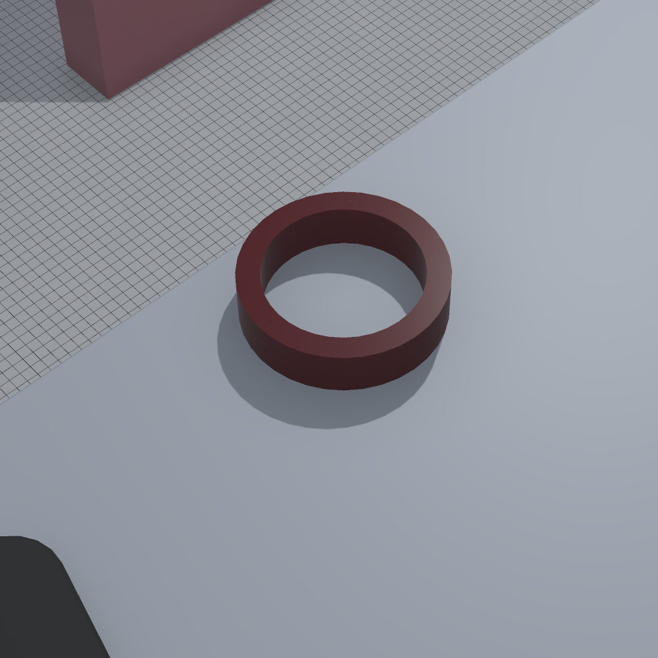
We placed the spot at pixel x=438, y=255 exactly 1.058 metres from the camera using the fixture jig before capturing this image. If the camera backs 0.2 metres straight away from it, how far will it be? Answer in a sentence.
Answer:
That would be 1.258 metres.
